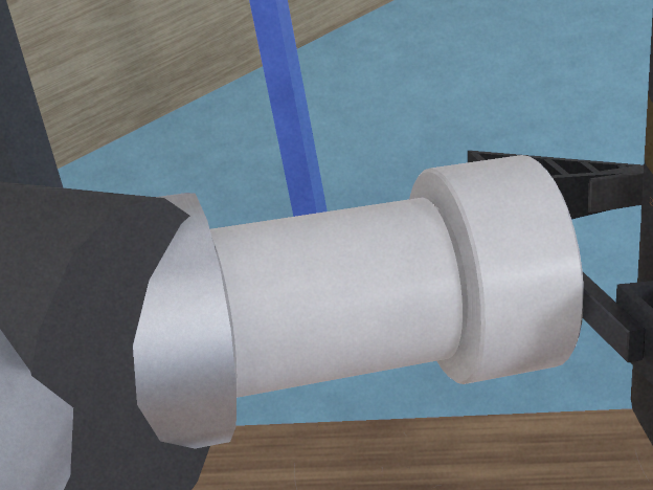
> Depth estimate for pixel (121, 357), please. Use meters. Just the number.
0.389
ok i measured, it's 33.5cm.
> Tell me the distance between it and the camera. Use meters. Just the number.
0.335
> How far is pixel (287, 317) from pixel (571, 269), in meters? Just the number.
0.079
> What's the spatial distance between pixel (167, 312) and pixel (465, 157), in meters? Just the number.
1.957
